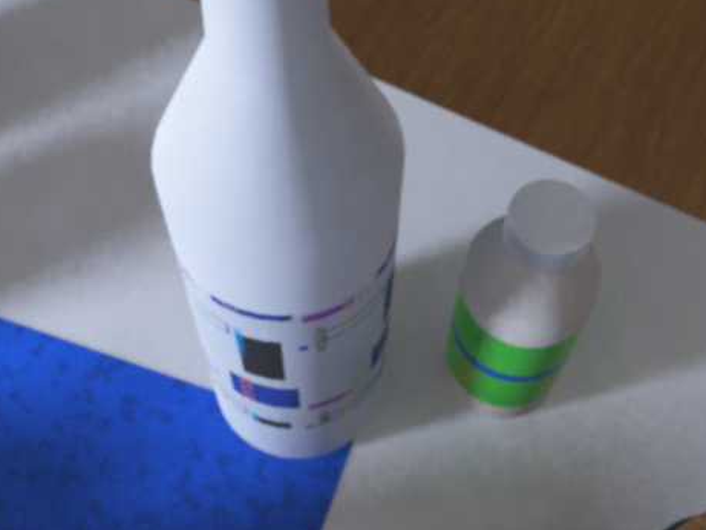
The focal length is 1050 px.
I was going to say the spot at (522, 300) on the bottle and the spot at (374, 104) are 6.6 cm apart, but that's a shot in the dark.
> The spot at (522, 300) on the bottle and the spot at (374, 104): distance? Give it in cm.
11.8
